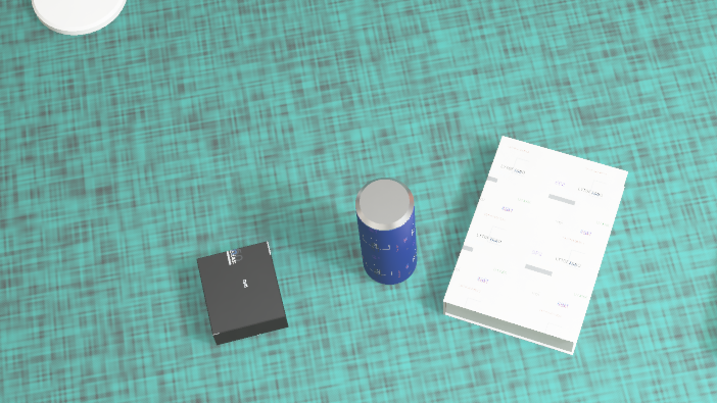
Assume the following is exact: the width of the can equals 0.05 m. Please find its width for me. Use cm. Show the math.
True span ~ 5.0 cm (as stated)
There's nothing to calculate: the width is 5.0 cm.
